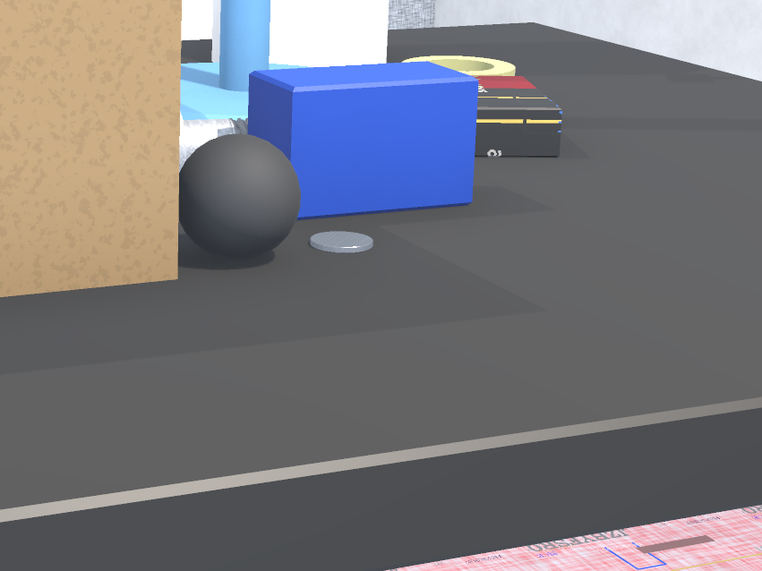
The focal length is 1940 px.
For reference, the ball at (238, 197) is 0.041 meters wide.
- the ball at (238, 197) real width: 0.041 meters
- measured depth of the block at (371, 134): 0.729 meters
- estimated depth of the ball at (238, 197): 0.647 meters
